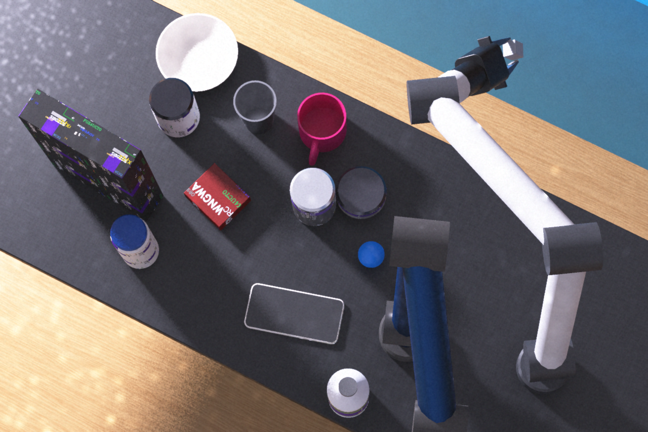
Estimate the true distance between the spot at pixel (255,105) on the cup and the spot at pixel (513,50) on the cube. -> 0.46 m.
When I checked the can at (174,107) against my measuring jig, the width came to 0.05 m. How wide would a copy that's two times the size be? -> 0.1 m.
